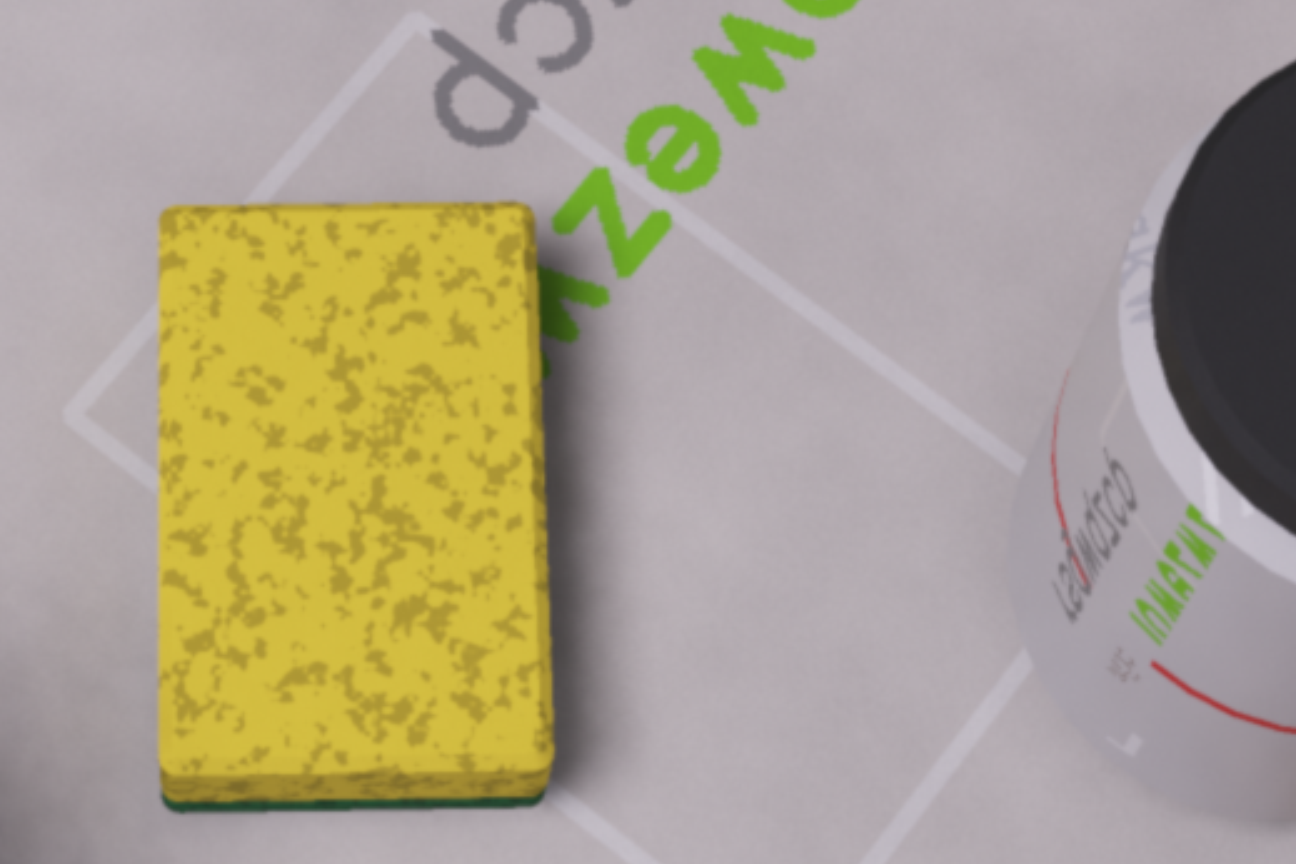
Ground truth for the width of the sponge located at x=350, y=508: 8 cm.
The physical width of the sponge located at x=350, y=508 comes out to 8 cm.
